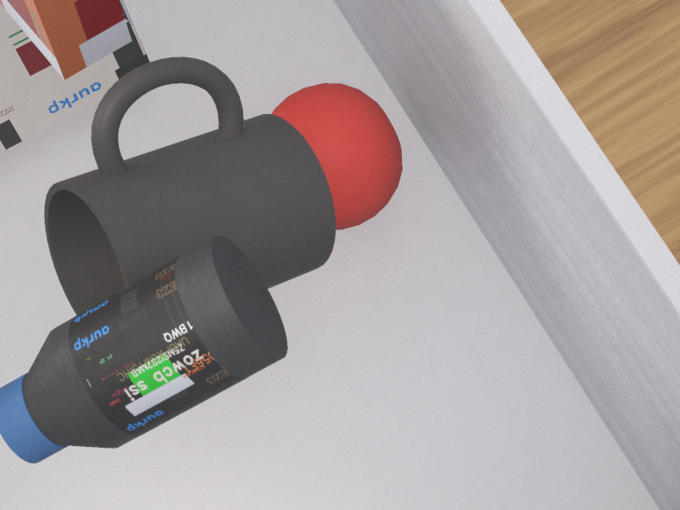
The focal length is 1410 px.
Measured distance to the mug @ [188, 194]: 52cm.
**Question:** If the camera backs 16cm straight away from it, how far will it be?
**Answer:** 68cm

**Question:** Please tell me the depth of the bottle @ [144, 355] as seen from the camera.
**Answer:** approx. 46.5cm

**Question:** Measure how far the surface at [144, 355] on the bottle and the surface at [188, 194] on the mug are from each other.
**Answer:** approx. 7.9cm

